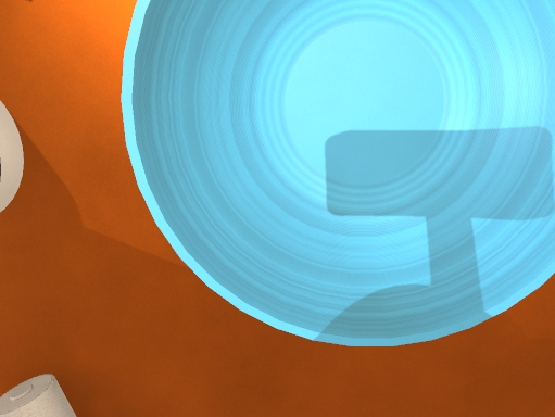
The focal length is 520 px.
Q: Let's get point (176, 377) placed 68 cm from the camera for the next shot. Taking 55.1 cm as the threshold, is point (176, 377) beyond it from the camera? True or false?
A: false
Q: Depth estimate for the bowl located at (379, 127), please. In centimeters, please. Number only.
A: 18.8
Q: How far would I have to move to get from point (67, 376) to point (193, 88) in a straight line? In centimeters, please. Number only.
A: 14.3
